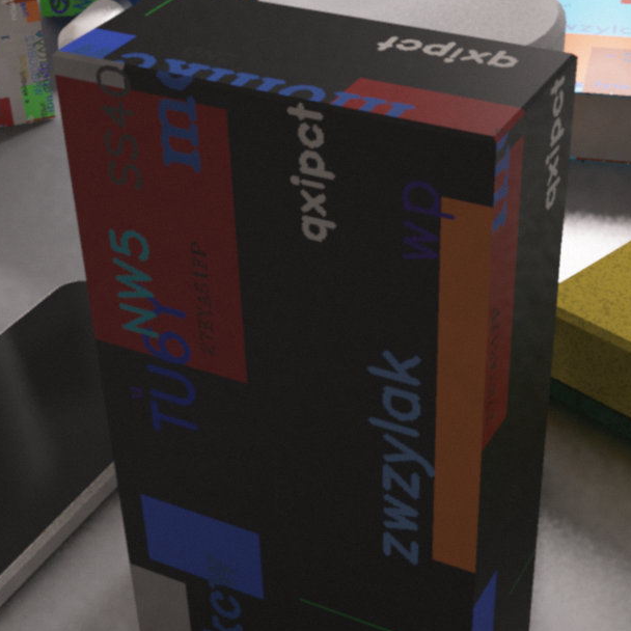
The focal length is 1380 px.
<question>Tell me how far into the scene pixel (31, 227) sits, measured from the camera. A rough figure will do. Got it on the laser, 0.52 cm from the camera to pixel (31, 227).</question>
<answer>0.52 cm can't be right. It looks like about 0.52 m.</answer>
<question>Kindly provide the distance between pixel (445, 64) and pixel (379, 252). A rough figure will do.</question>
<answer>Approx. 0.03 m</answer>
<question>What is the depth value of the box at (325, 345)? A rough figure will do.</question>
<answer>Approx. 0.26 m</answer>
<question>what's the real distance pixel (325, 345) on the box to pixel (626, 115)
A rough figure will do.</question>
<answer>Approx. 0.32 m</answer>
